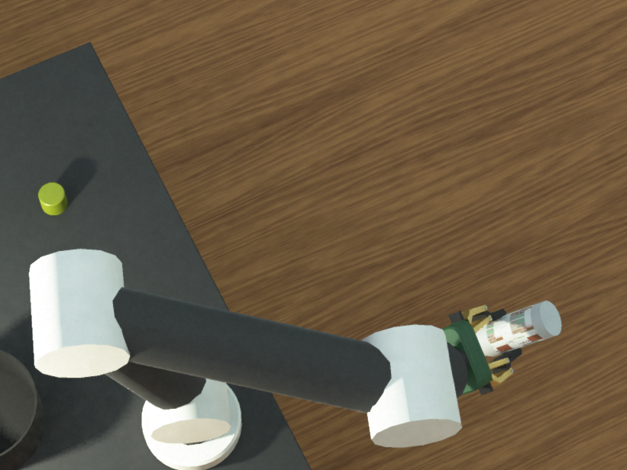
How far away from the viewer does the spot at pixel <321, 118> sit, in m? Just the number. 3.23
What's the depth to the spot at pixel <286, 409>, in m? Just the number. 2.96
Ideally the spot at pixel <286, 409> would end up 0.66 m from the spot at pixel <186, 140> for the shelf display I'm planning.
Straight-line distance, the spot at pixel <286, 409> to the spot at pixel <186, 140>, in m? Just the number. 0.63
